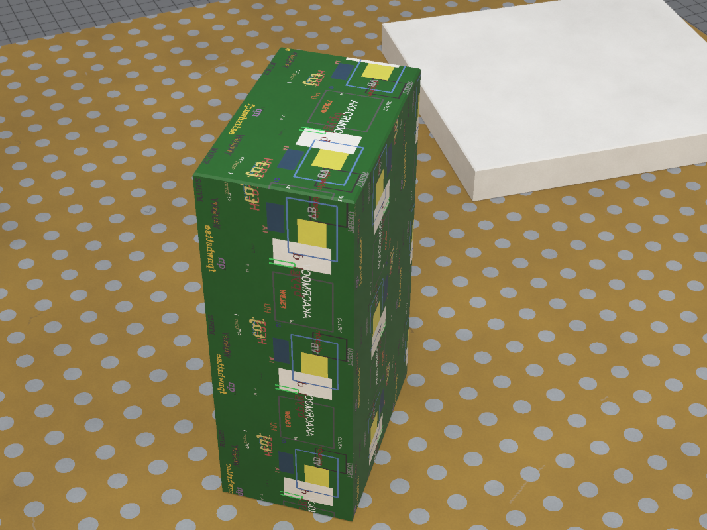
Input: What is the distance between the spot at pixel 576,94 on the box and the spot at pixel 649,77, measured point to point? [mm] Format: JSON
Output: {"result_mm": 53}
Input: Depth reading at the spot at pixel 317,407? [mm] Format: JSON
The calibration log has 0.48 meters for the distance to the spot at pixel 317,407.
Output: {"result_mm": 480}
